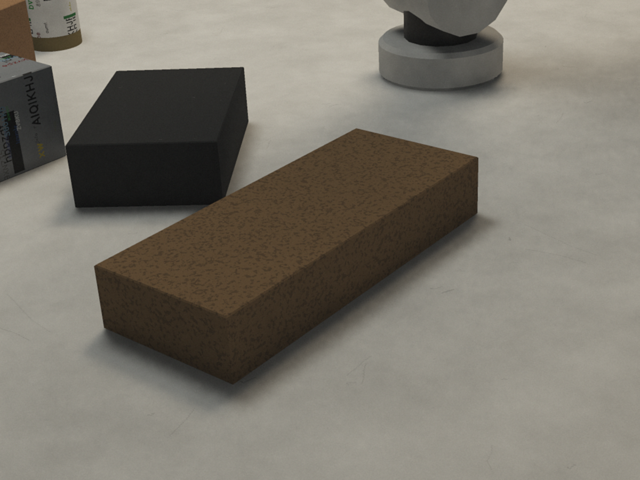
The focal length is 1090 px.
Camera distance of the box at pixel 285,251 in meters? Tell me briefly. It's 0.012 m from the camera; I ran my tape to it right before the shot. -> About 0.623 m, going by the photo. Is 0.012 m a typo?
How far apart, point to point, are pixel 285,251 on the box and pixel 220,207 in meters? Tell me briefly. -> That's roughly 0.076 m.
